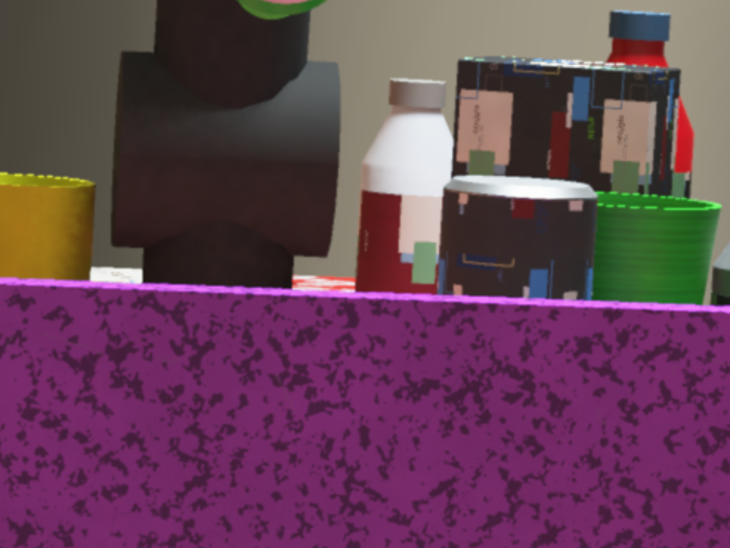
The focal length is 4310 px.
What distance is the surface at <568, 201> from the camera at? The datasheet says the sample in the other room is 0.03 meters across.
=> Around 1.81 meters.
